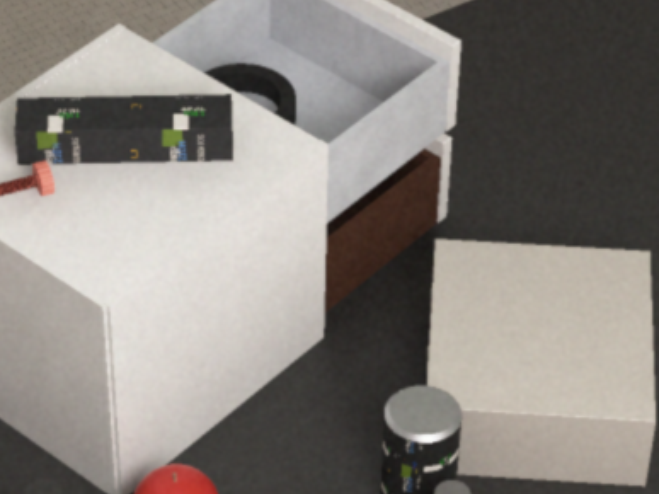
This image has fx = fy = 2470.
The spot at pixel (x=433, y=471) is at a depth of 2.1 meters.
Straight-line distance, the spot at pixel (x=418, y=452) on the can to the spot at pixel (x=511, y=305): 0.2 meters.
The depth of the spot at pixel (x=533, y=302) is 2.2 meters.
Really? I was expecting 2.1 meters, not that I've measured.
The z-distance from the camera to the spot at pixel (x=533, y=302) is 2.2 meters.
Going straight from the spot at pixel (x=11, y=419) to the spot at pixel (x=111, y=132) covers 0.3 meters.
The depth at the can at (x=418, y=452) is 2.1 meters.
